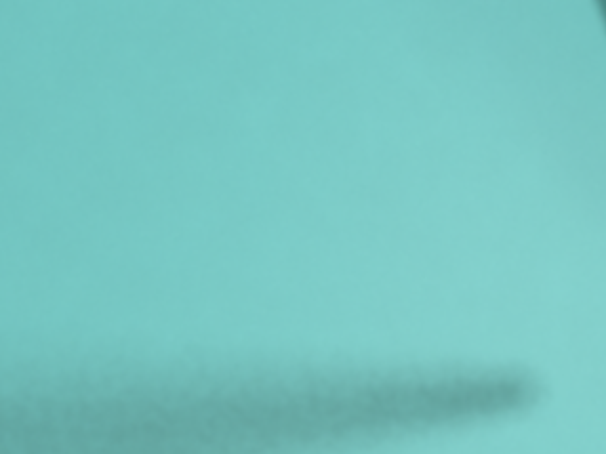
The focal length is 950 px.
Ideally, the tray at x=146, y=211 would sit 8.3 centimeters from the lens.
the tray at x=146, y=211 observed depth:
12.1 centimeters.
